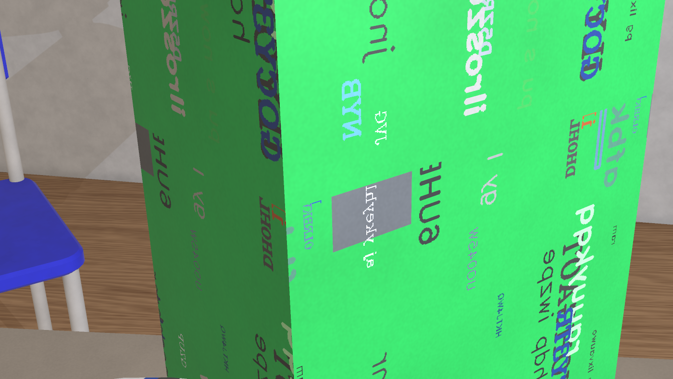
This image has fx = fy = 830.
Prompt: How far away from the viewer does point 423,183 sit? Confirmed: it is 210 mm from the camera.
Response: 210 mm

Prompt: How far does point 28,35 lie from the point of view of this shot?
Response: 3538 mm

